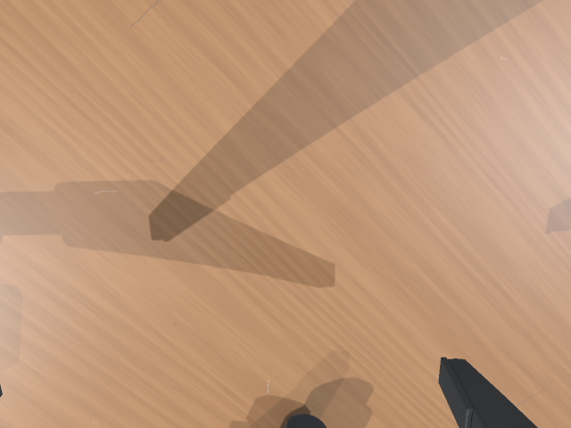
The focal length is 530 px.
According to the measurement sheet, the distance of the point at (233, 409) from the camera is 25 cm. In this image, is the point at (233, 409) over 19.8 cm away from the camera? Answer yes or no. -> yes
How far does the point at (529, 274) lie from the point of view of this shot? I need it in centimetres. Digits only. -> 22.8
